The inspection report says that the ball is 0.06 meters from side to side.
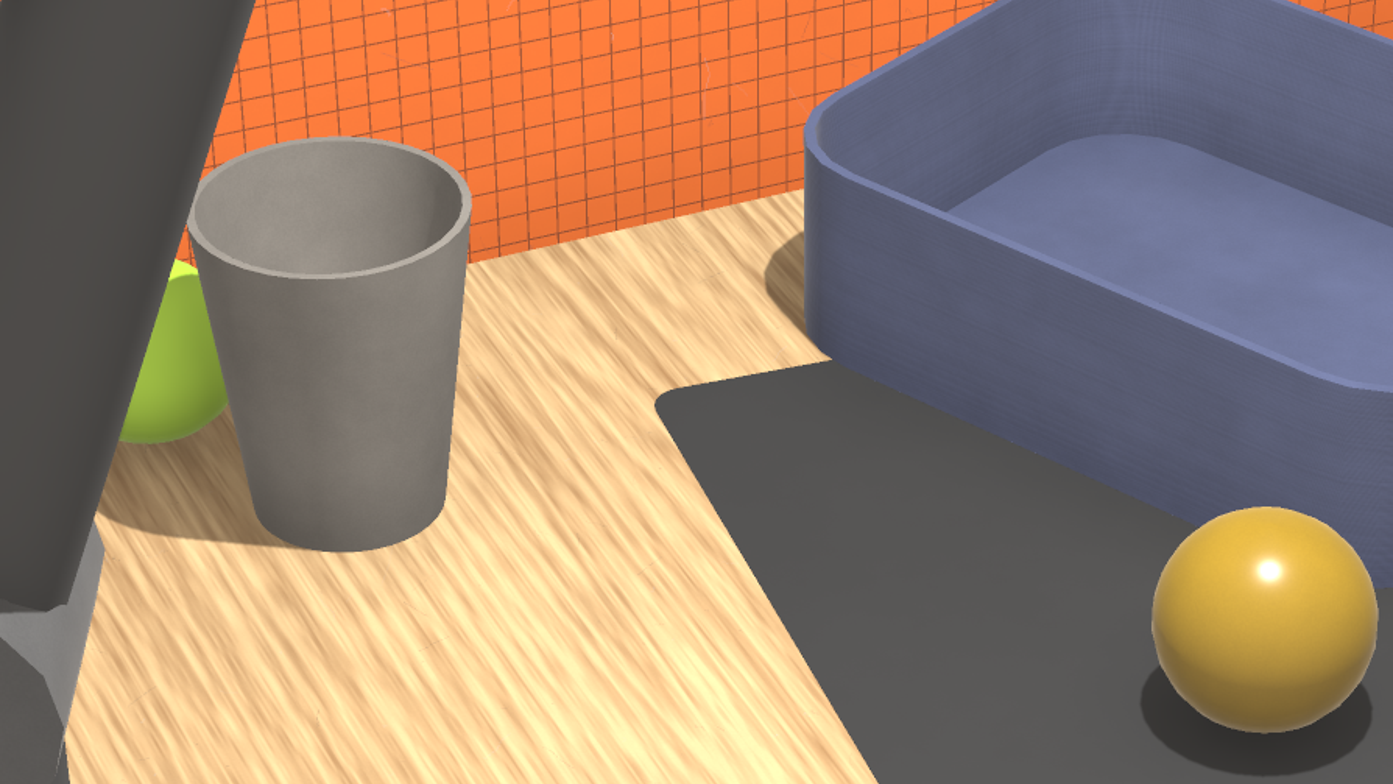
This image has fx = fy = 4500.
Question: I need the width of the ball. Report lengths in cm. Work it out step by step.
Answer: Actual size = 6.0 cm (your figure)
So the width is 6.0 cm.
